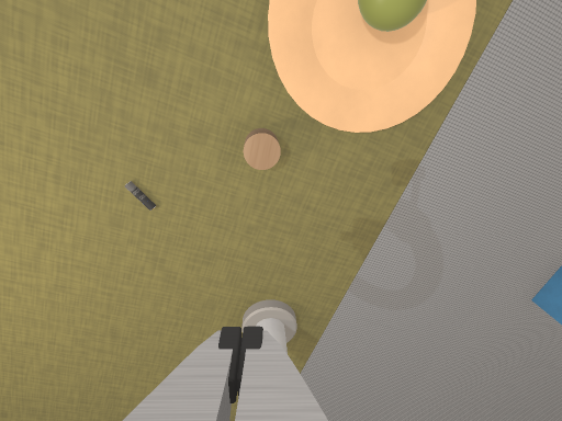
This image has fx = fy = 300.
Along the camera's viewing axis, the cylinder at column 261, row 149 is 14 inches out.
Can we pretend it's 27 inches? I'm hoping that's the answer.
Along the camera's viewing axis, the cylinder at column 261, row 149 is 14 inches out.
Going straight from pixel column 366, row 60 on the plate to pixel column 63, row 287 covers 21 inches.
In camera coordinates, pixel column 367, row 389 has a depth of 61 inches.
